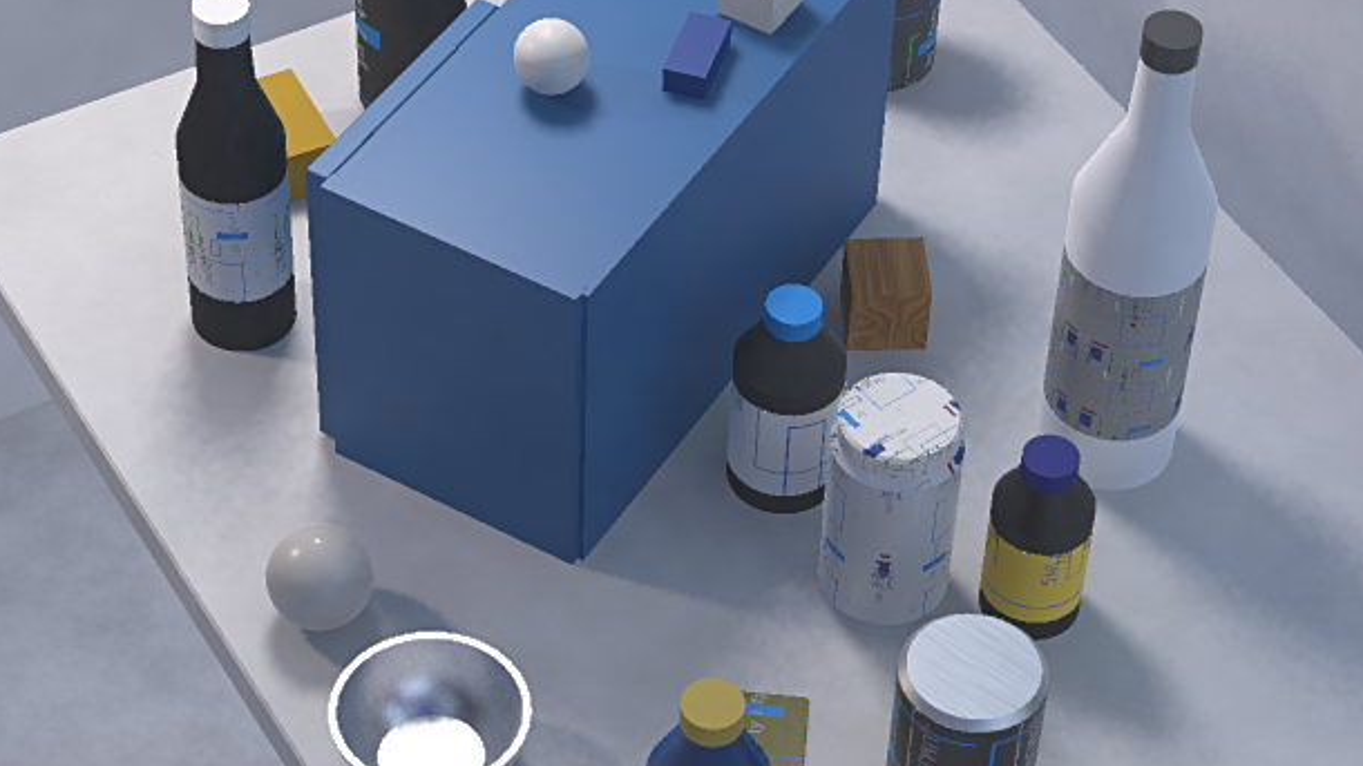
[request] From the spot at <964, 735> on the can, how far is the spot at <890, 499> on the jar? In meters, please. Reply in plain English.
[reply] 0.15 meters or so.
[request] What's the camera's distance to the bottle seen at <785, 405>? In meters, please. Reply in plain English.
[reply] Its depth is about 1.92 meters.
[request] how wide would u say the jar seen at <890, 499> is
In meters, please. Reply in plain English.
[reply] Probably around 0.07 meters.
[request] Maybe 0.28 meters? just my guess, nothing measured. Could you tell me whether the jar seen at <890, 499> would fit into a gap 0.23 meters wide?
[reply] Yes.
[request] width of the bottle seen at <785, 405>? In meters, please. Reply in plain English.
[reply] 0.06 meters, roughly.
